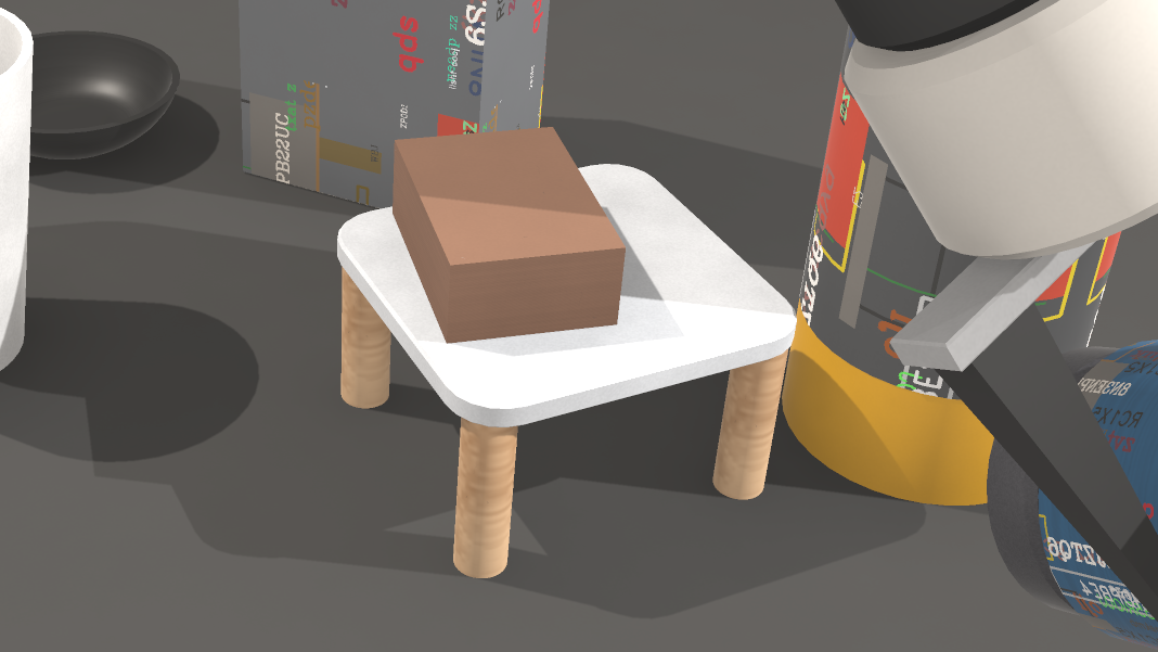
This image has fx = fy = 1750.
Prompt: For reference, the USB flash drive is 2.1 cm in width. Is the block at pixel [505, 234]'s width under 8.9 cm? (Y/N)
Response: Y.

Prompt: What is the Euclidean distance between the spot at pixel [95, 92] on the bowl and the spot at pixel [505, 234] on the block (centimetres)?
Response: Approx. 29.2 cm.

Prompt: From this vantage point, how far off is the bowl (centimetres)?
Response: Approx. 72 cm.

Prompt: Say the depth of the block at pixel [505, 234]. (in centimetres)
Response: Approx. 48.6 cm.

